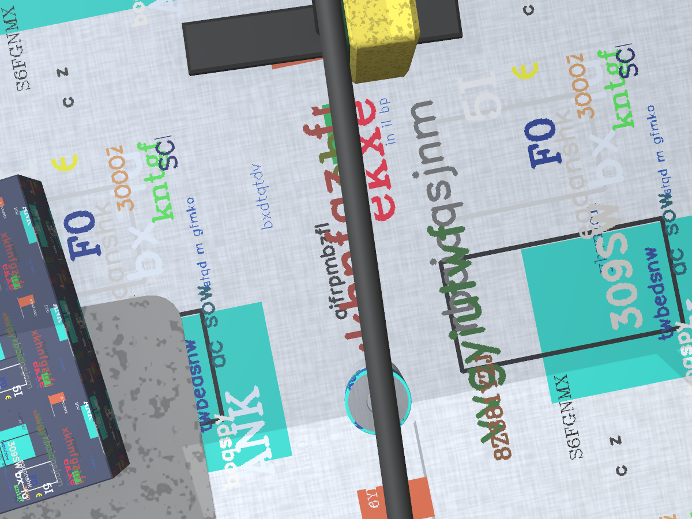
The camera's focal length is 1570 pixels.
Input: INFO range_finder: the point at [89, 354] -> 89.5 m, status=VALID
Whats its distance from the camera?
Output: I think there's been a mix-up: it looks like 89.5 centimetres, not 89.5 m.
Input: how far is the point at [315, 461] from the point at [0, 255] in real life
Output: 21.8 centimetres
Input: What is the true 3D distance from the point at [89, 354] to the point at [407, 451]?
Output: 19.2 centimetres
